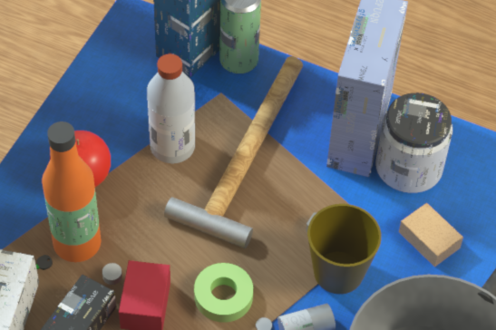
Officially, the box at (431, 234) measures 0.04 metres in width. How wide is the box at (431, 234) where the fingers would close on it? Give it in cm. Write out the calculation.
True size ≈ 4.0 cm (as stated)
There's nothing to calculate: the width is 4.0 cm.
